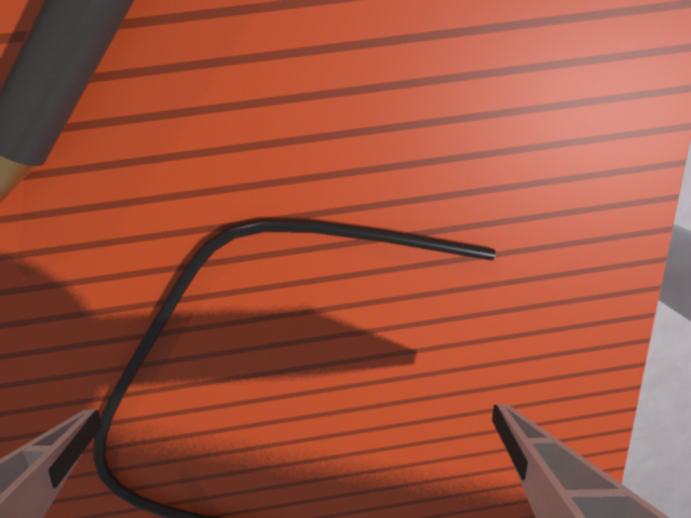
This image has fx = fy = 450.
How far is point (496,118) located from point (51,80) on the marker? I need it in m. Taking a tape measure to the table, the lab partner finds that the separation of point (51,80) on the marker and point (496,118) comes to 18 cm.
0.18 m
